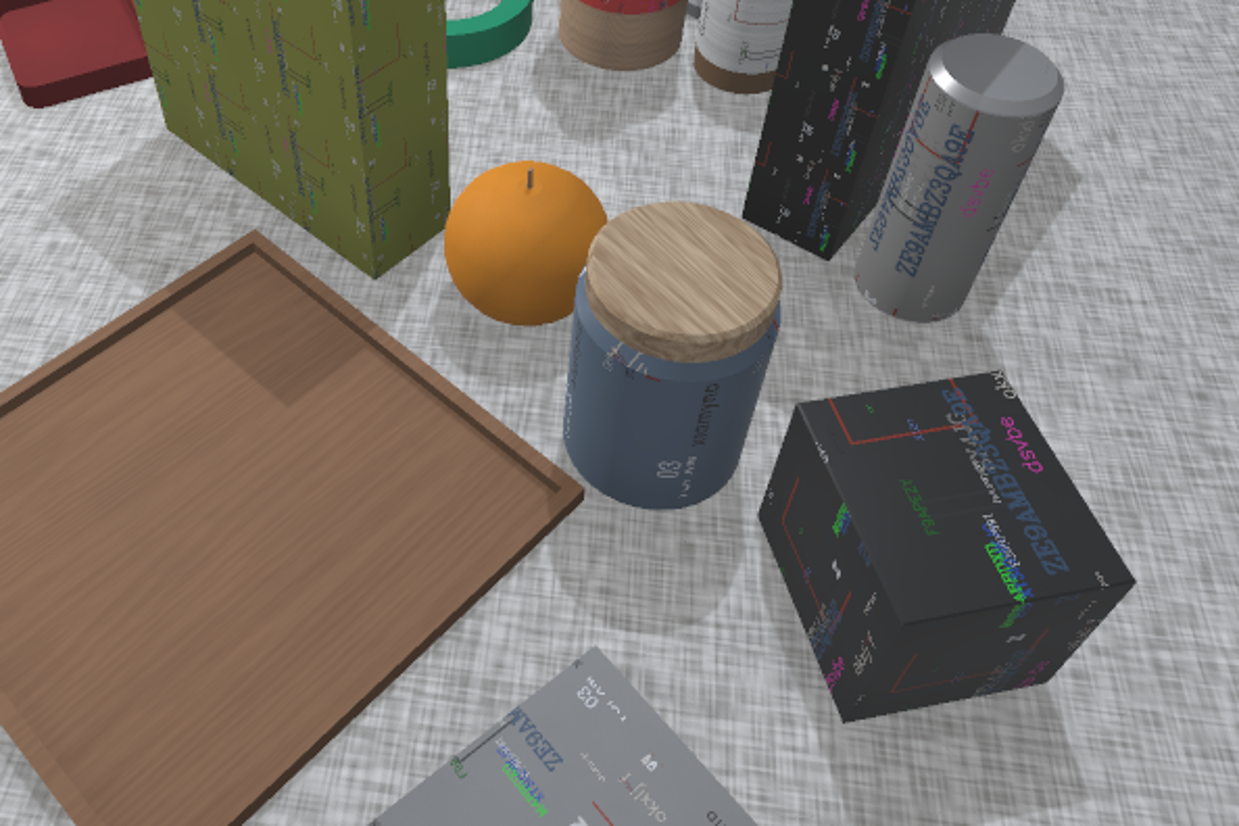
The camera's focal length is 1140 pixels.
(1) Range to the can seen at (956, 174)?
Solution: The camera depth at the can seen at (956, 174) is 18.7 inches.
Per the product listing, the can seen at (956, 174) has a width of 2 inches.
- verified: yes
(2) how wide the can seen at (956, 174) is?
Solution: The can seen at (956, 174) measures 2 inches across.
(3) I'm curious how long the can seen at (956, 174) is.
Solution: Along its longest axis, the can seen at (956, 174) measures 5.3 inches.
